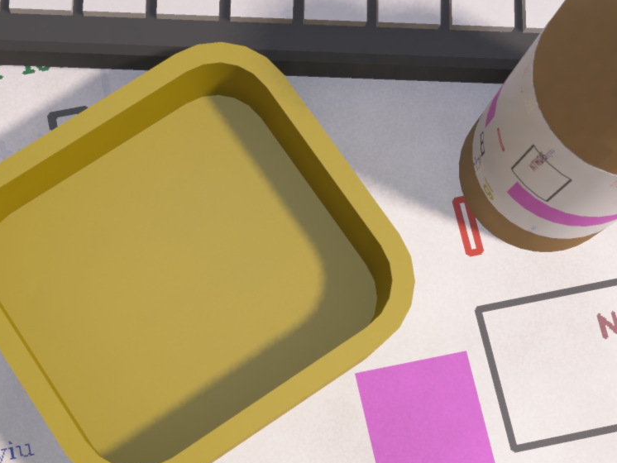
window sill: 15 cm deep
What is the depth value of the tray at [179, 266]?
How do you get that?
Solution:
Actual size ~ 9.4 cm
Edges: (14, 373), (341, 155)
Apparent size = sqrt((341 - 14)**2 + (373 - 155)**2) = 393 px
Focal length ~ 1120 px
Depth = focal length * actual size / apparent size = 1120 * 9.4 / 393 = 26.8 cm
